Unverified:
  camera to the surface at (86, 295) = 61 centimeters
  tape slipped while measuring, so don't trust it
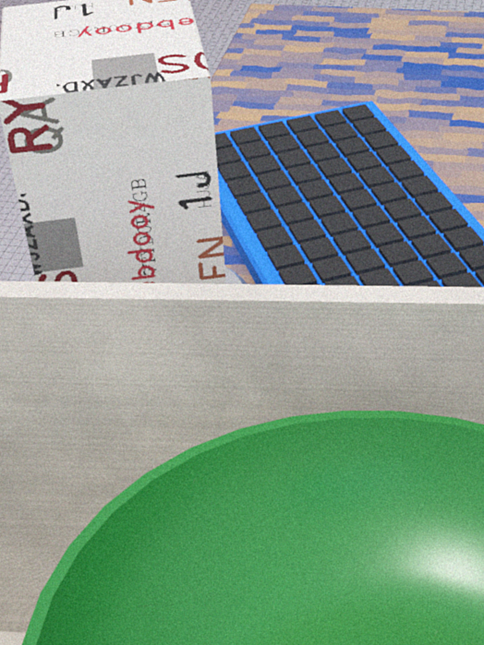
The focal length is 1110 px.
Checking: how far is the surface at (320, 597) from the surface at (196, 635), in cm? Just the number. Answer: 3.6
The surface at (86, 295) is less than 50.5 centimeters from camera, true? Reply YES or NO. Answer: YES
